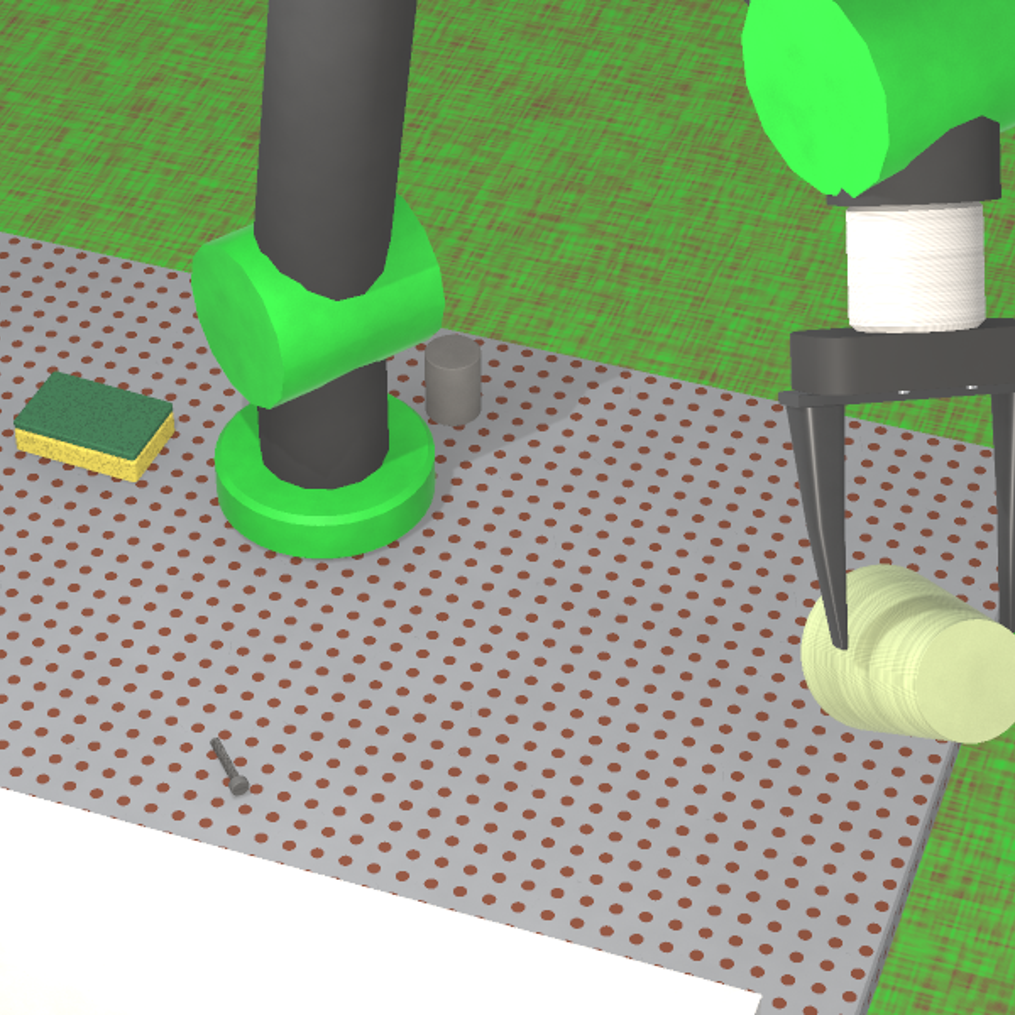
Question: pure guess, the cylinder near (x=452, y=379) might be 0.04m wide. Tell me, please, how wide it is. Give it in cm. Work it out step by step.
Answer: Distance from the camera ≈ 212.0 cm
Endpoints: (425, 380), (479, 380)
Size in pixels = 479 - 425 = 54 px
Focal length ≈ 3340 px
Actual size = distance from the camera × size in pixels / focal length = 212.0 × 54 / 3340 = 3.4 cm
